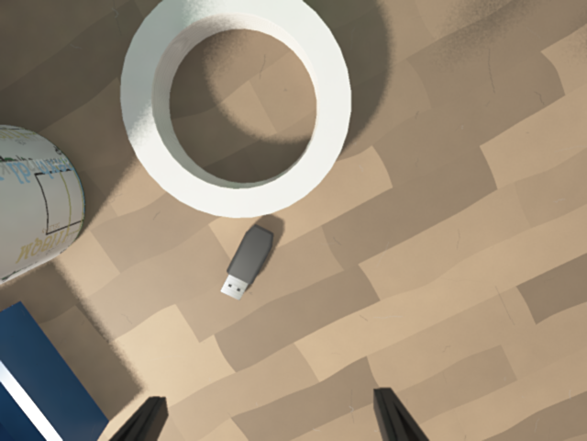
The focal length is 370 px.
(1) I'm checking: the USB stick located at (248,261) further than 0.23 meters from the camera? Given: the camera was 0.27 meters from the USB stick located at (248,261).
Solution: Yes.
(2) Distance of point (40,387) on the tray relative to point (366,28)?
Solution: 0.35 meters.
